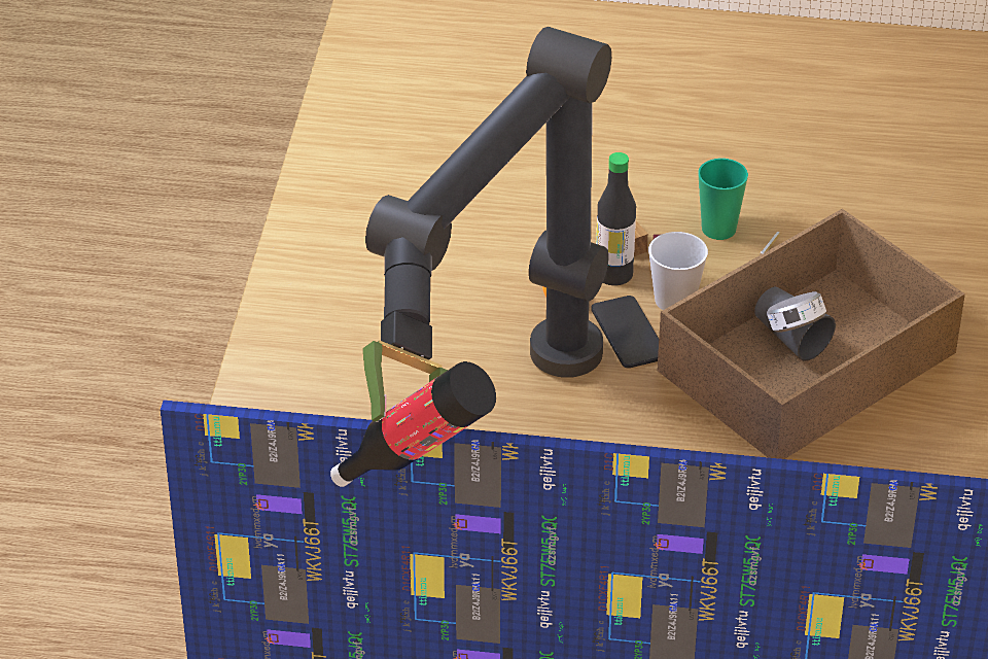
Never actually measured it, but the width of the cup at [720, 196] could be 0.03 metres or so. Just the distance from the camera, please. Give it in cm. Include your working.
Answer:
Actual size ≈ 6.6 cm
Opposite edges: (700, 199), (742, 199)
Apparent size = 742 - 700 = 42 px
Focal length ≈ 2750 px
Depth = focal length * actual size / apparent size = 2750 * 6.6 / 42 = 432.1 cm
